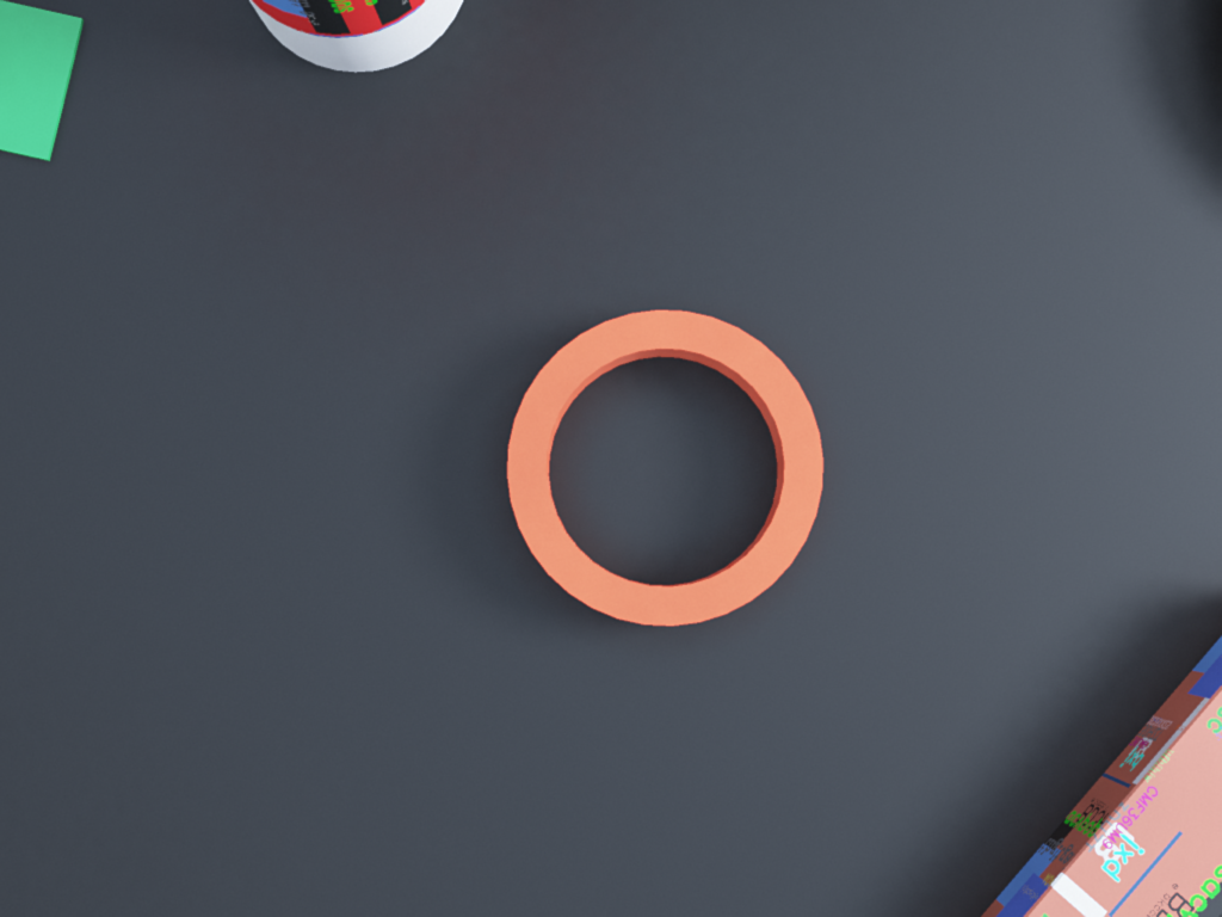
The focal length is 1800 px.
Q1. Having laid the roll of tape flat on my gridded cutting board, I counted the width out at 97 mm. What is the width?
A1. 97 mm

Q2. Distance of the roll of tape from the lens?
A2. Depth: 560 mm.

